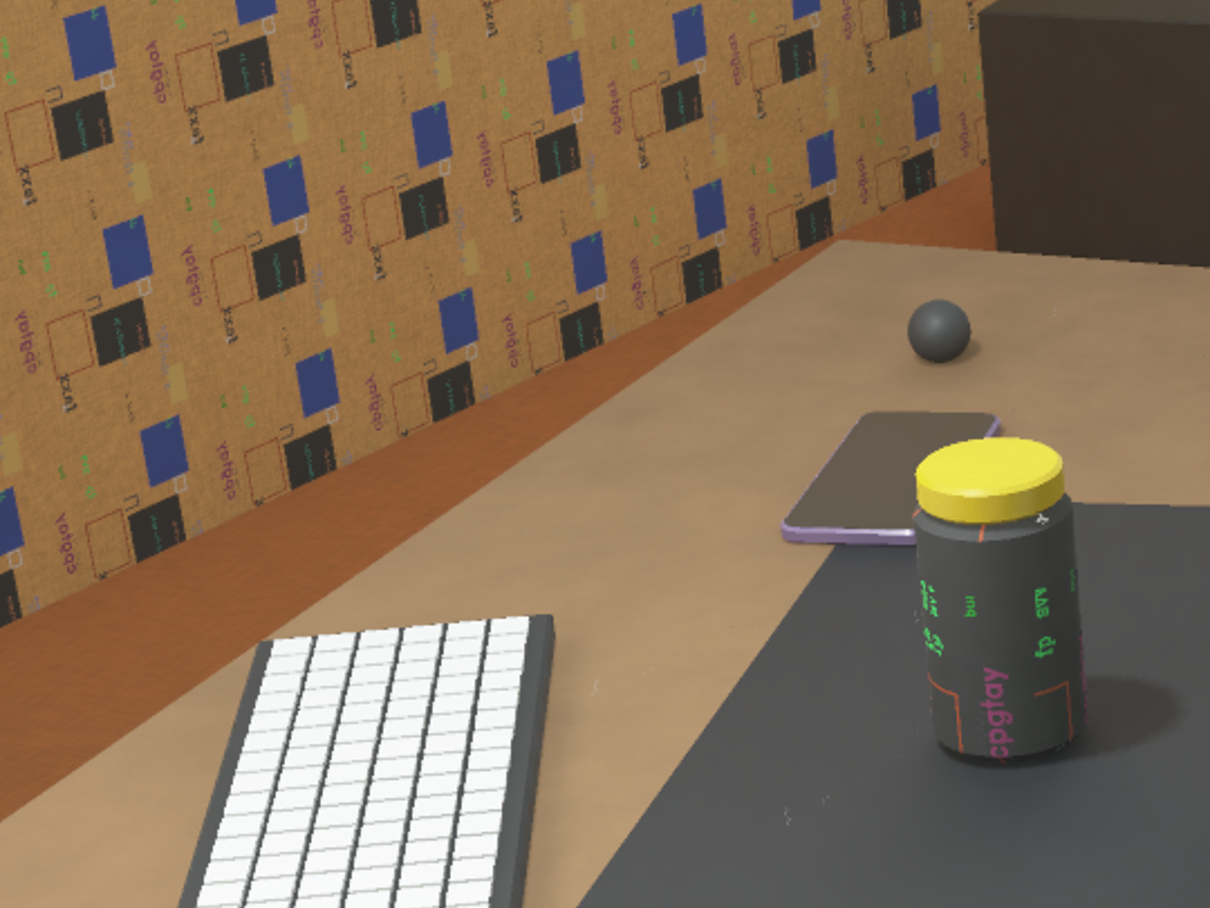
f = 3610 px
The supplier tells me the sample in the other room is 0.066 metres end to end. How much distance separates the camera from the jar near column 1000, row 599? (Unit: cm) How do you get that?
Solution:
True size ≈ 12.9 cm
Opposite edges: (987, 440), (1012, 760)
Size in the image = sqrt((1012 - 987)^2 + (760 - 440)^2) = 321 px
Depth = focal length * true size / size in the image = 3610 * 12.9 / 321 = 145.1 cm
